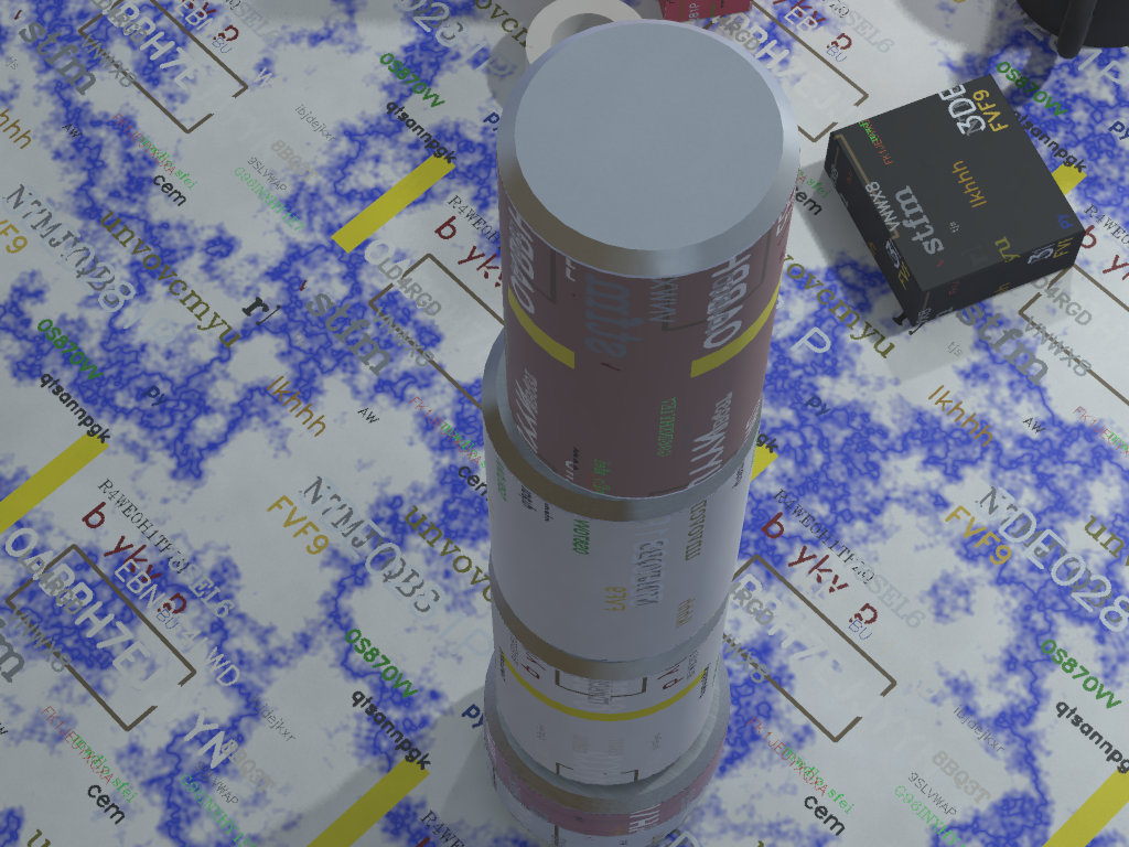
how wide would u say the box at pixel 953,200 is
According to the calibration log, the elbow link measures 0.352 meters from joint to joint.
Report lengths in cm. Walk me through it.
Depth ≈ 96.7 cm
Opposite edges: (868, 245), (1037, 151)
Size in the image = √((1037 − 868)² + (245 − 151)²) = 193 px
Focal length ≈ 2390 px
Real size = depth × size in the image ÷ focal length = 96.7 × 193 ÷ 2390 = 7.8 cm
